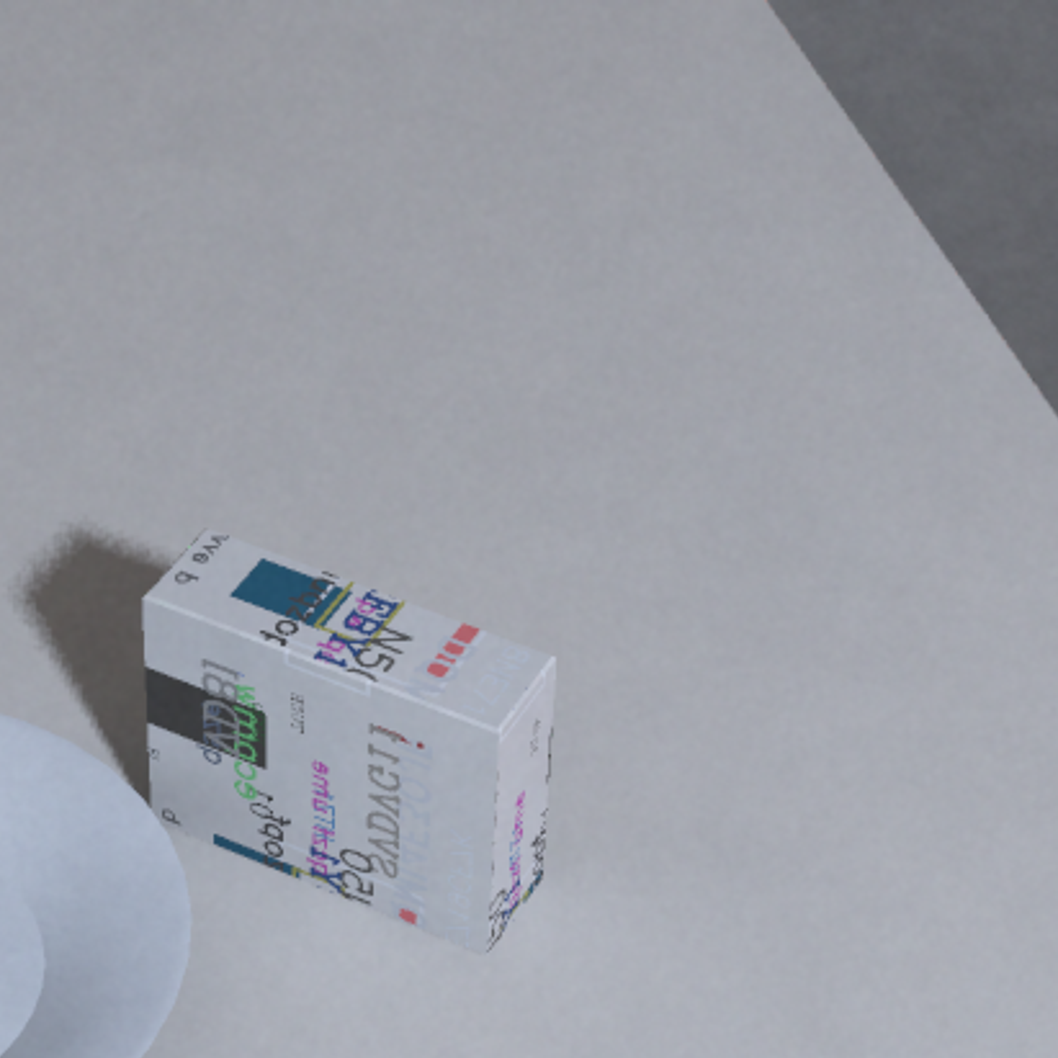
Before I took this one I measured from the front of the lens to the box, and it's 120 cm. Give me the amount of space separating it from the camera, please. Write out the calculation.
Depth = 120.0 cm (from the question)
No estimate is needed, so the answer is 120.0 cm.
